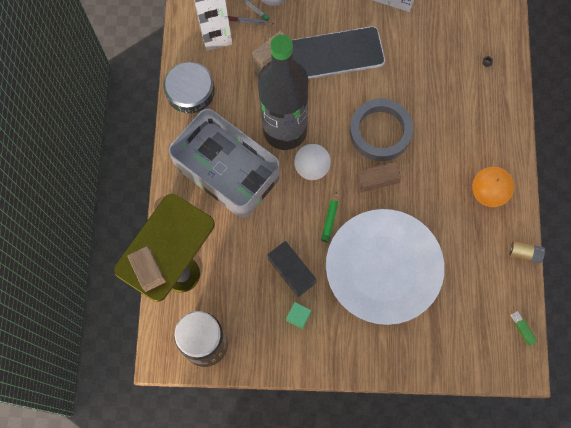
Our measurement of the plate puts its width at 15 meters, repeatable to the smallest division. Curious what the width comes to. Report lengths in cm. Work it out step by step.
15 meters can't be right, so I'll go by the picture.
Depth ~ 133.3 cm
Opposite edges: (325, 267), (444, 267)
Size in pixels = 444 - 325 = 119 px
Focal length ~ 840 px
Real size = depth * size in pixels / focal length = 133.3 * 119 / 840 = 18.9 cm
